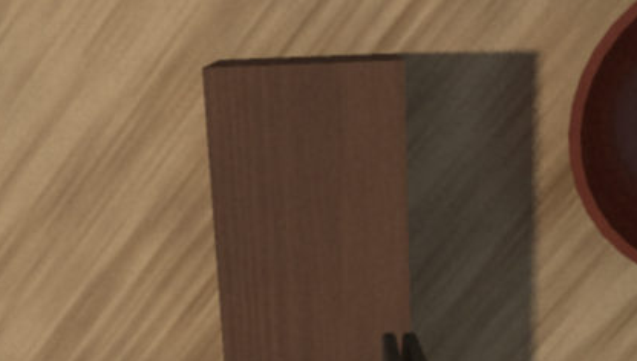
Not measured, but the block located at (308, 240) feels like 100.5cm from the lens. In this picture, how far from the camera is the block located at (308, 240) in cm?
20.3

